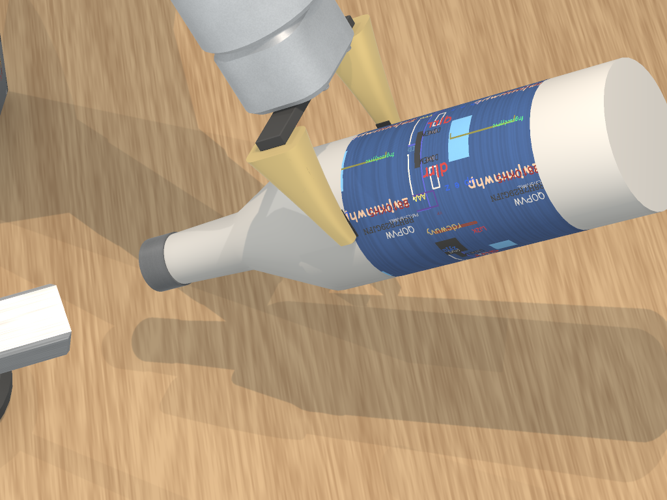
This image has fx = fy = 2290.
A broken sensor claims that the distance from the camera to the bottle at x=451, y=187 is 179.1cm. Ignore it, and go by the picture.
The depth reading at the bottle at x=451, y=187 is 111cm.
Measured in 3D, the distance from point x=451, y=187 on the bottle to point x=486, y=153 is 2.5cm.
